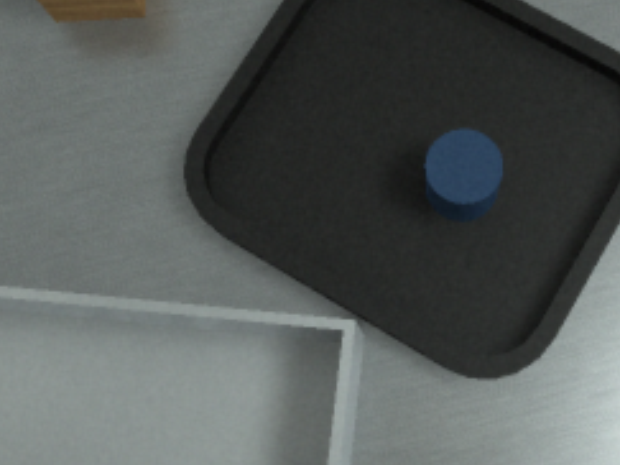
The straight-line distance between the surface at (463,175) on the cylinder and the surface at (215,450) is 12.6 cm.
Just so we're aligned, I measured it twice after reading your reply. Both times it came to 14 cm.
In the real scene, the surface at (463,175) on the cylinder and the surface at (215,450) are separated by 14 cm, point to point.
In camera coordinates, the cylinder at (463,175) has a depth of 34.8 cm.
